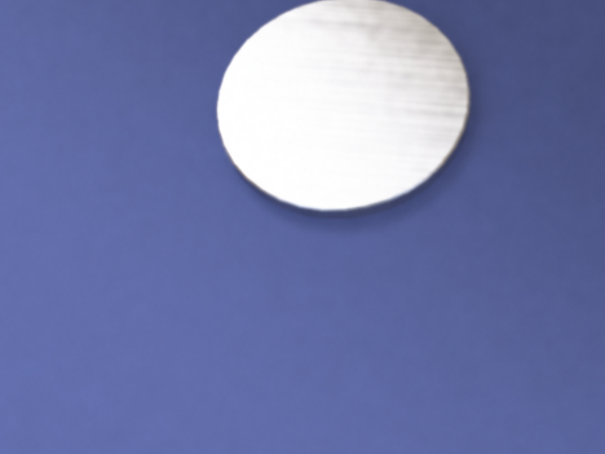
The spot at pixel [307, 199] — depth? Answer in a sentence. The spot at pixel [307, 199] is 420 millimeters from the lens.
The z-distance from the camera to the spot at pixel [307, 199] is 420 millimeters.
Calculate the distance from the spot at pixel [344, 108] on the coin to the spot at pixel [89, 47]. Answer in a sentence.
Going straight from the spot at pixel [344, 108] on the coin to the spot at pixel [89, 47] covers 34 millimeters.
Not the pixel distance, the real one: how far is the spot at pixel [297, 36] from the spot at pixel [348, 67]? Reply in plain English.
Straight-line distance, the spot at pixel [297, 36] to the spot at pixel [348, 67]: 8 millimeters.
